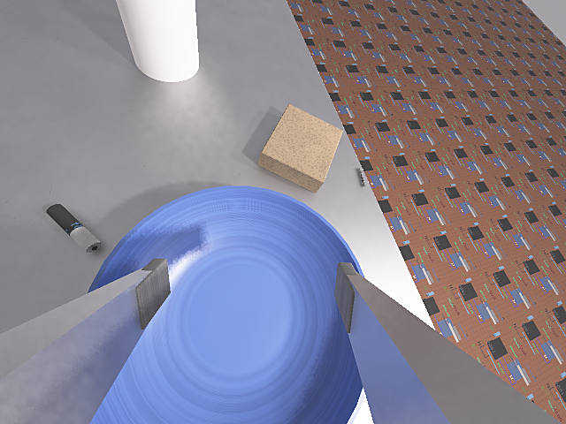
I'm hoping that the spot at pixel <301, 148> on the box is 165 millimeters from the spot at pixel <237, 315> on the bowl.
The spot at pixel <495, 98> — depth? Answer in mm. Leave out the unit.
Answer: 2120
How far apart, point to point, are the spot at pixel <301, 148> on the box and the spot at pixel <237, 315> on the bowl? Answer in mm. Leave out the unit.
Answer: 161
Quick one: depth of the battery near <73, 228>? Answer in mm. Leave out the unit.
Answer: 181
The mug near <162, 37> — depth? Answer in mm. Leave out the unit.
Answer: 228
